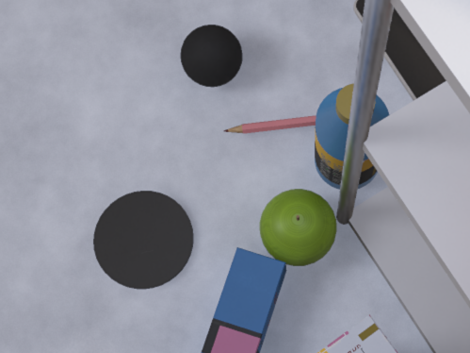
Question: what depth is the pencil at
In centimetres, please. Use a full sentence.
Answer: Along the camera's viewing axis, the pencil is 89.3 cm out.

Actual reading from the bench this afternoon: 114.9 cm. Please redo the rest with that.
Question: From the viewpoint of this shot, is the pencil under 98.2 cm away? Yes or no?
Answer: no

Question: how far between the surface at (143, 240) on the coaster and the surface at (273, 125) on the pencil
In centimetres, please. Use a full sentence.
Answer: The segment joining the surface at (143, 240) on the coaster and the surface at (273, 125) on the pencil has a length of 20.2 cm.

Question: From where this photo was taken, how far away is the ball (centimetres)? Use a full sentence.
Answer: The range from the camera to the ball is 111 cm.

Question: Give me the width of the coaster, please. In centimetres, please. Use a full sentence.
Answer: The true width of the coaster is 11.4 cm.

